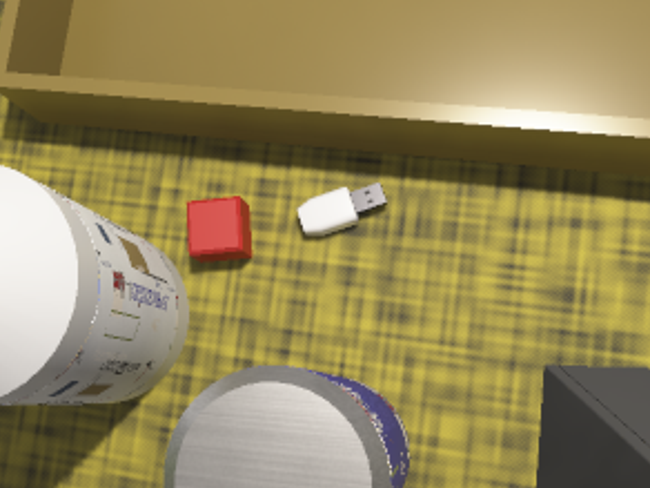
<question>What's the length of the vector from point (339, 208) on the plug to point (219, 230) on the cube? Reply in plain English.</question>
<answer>Straight-line distance, point (339, 208) on the plug to point (219, 230) on the cube: 45 millimeters.</answer>
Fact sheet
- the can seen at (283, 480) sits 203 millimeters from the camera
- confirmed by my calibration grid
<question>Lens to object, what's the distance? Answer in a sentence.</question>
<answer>In camera coordinates, the can seen at (283, 480) has a depth of 203 millimeters.</answer>
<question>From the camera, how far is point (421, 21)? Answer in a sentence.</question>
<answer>The depth at point (421, 21) is 354 millimeters.</answer>
